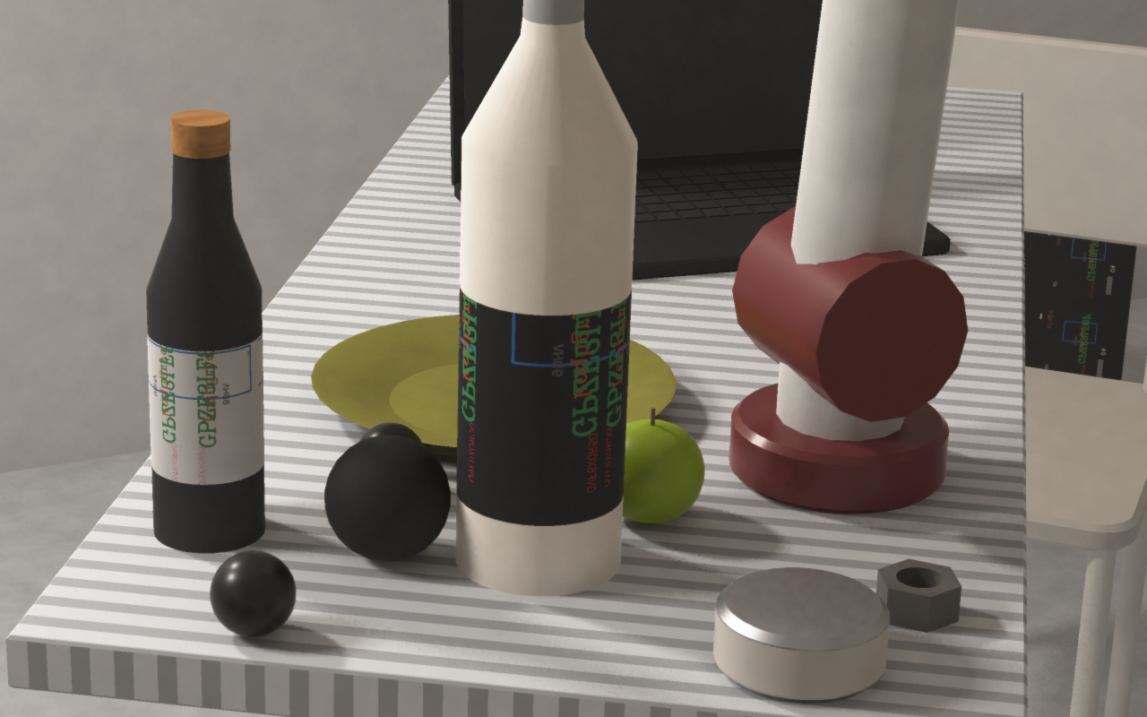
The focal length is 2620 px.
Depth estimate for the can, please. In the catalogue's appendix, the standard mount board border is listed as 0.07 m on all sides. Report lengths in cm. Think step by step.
Physical size ≈ 8.3 cm
Endpoints: (714, 628), (887, 642)
Apparent size = √((887 - 714)² + (642 - 628)²) = 174 px
Depth = focal length · physical size / apparent size = 2620 · 8.3 / 174 = 125.0 cm
